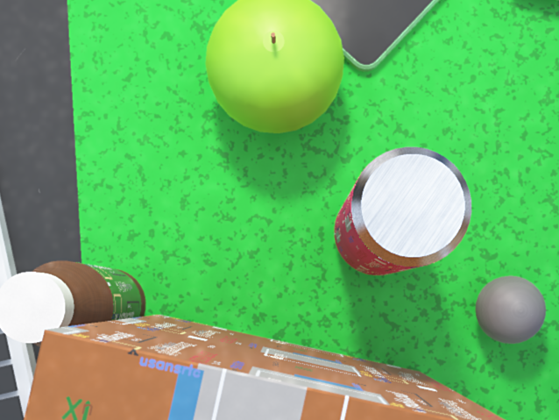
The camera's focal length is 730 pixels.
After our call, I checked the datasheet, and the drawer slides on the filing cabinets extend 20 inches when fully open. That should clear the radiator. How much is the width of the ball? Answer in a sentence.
It measures about 1.5 inches.
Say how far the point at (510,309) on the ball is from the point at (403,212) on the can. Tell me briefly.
5 inches
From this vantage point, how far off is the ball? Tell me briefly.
Approximately 16.2 inches.
